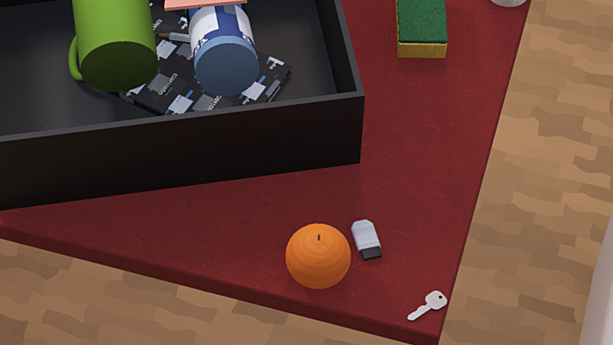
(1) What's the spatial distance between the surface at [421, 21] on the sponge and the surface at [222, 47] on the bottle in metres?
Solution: approx. 0.27 metres
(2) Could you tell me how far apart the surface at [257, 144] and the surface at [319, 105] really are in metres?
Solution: approx. 0.09 metres
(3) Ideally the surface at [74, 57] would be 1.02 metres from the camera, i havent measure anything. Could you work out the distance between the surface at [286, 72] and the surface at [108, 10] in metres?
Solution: approx. 0.22 metres
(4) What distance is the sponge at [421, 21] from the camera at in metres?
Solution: approx. 1.84 metres
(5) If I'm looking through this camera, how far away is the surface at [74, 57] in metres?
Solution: approx. 1.83 metres
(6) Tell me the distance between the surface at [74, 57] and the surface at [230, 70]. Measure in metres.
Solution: approx. 0.22 metres
